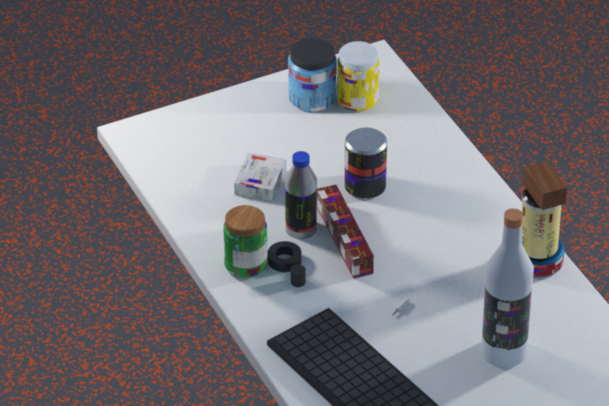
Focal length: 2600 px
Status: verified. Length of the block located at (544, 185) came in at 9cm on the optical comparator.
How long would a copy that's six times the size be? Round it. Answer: 54cm.
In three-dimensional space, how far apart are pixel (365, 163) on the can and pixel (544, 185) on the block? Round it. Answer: 39cm.
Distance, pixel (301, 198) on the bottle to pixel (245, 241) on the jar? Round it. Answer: 15cm.
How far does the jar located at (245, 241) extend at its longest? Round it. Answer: 13cm.
